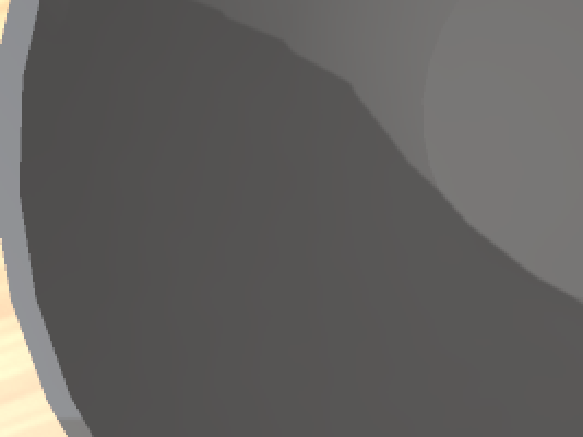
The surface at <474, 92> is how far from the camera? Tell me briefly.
Its depth is about 178 millimetres.

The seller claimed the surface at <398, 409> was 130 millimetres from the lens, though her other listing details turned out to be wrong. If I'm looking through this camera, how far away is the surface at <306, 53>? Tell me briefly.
Looks like 172 millimetres.

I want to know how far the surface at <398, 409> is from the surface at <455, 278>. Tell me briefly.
Roughly 23 millimetres.

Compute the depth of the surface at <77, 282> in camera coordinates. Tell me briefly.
Roughly 149 millimetres.

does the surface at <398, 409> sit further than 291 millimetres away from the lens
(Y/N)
N

